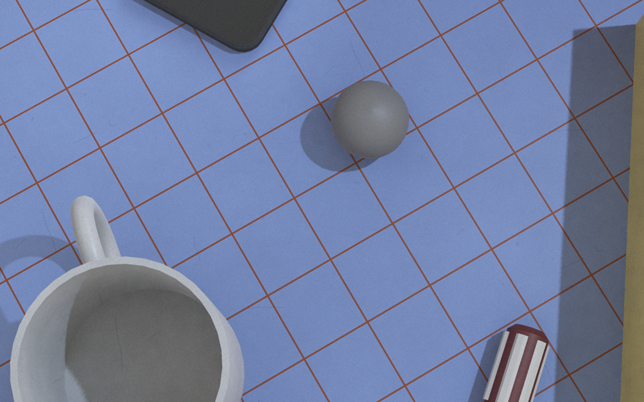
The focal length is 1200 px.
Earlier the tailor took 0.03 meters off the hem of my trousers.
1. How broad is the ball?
roughly 0.037 meters
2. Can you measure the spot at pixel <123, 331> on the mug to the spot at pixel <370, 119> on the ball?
roughly 0.155 meters
